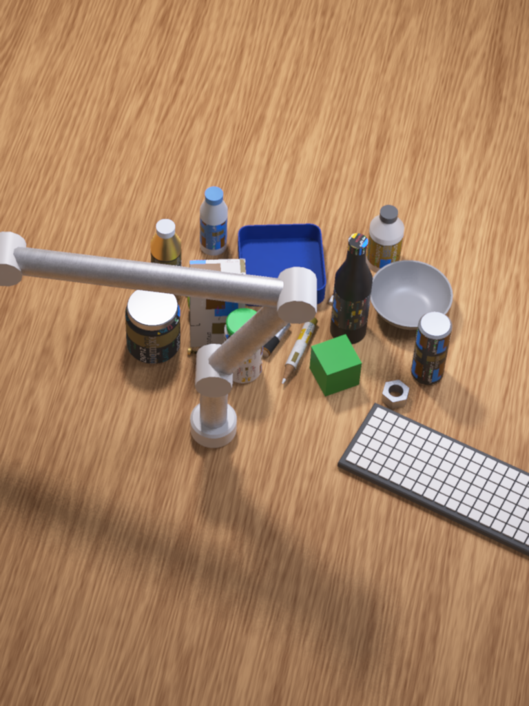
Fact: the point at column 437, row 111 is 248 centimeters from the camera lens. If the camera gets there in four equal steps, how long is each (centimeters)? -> 62 cm
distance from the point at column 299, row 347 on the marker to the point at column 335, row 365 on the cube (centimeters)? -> 7 cm
